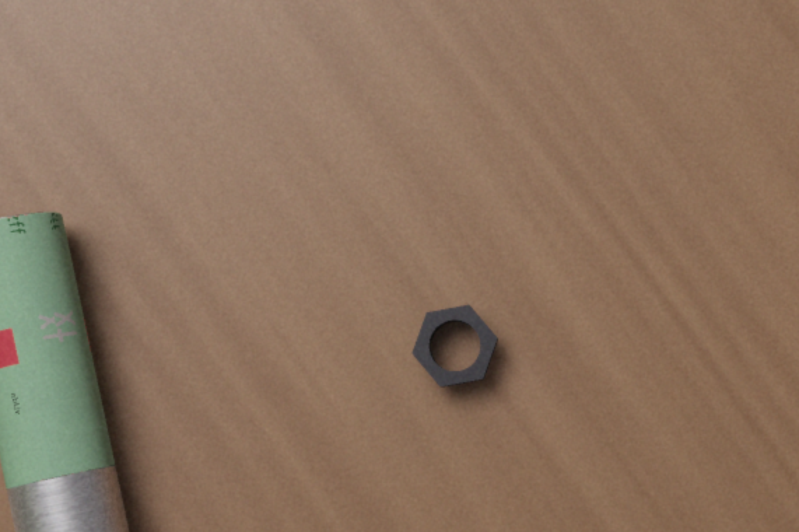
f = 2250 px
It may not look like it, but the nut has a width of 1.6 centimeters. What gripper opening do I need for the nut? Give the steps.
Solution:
Actual size ~ 1.6 cm (as stated)
Answer: 1.6 cm
